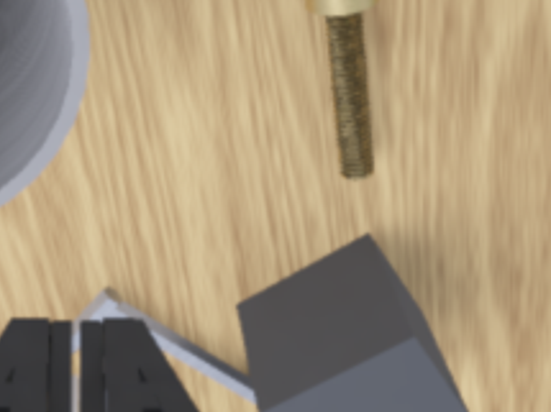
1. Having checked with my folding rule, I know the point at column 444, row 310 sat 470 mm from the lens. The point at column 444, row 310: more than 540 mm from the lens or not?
Nope
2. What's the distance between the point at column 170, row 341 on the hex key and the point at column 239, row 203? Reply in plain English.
I get 71 mm.
